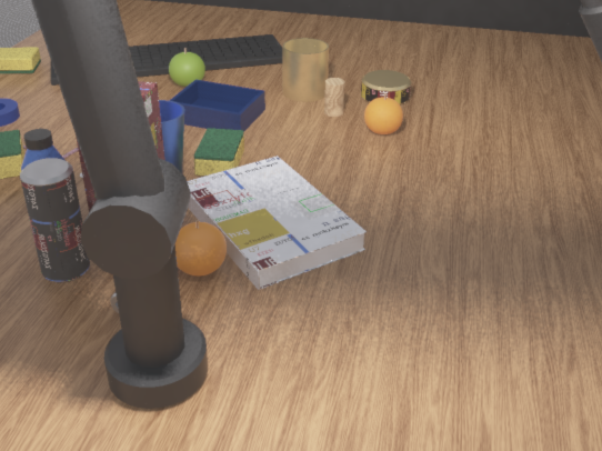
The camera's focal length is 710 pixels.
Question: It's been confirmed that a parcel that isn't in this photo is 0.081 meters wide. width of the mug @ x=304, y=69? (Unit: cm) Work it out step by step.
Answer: Depth ≈ 119.9 cm
Opposite edges: (283, 69), (327, 69)
Size in pixels = 327 − 283 = 44 px
True size = depth × size in pixels / focal length = 119.9 × 44 / 710 = 7.4 cm
